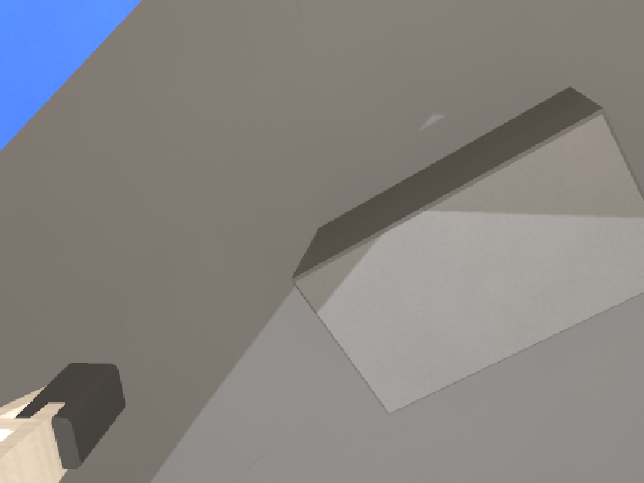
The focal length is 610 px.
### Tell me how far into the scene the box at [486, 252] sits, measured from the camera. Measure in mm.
About 129 mm

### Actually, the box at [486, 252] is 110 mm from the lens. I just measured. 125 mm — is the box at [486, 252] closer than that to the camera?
Yes

